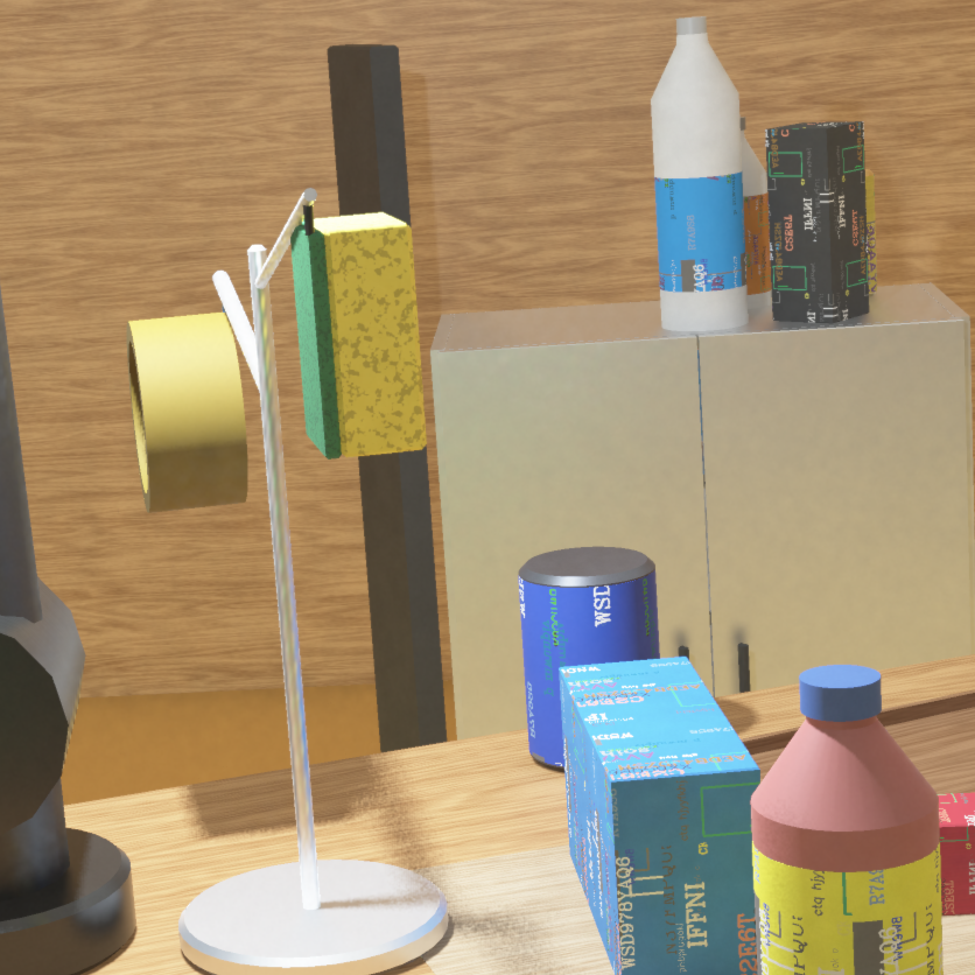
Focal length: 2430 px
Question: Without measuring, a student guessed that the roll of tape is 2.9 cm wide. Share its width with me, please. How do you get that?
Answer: Distance from the camera ≈ 116.5 cm
Edge pixels: (133, 417), (242, 406)
Span in pixels = √((242 - 133)² + (417 - 406)²) = 110 px
Real span = distance from the camera · span in pixels / focal length = 116.5 · 110 / 2430 = 5.3 cm
